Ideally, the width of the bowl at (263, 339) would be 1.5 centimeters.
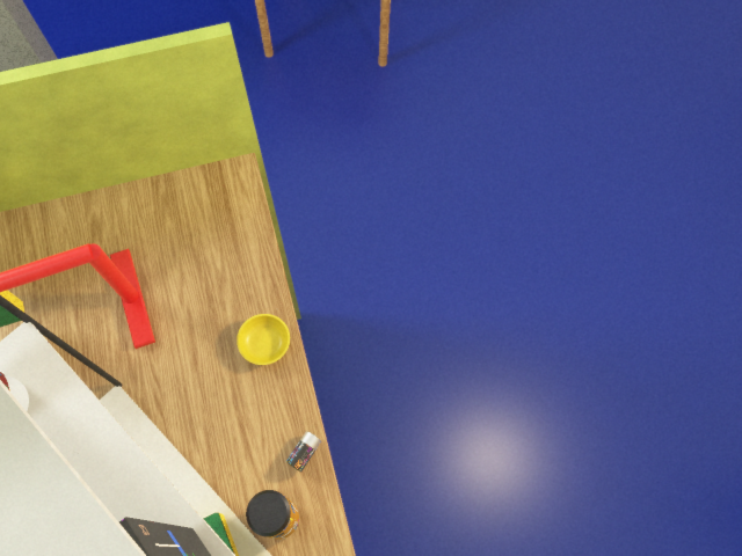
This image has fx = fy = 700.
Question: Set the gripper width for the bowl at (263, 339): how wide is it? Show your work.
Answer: Depth ≈ 103.2 cm
Endpoints: (237, 339), (289, 339)
Size in the image = 289 - 237 = 52 px
Actual size = depth * size in the image / focal length = 103.2 * 52 / 700 = 7.7 cm
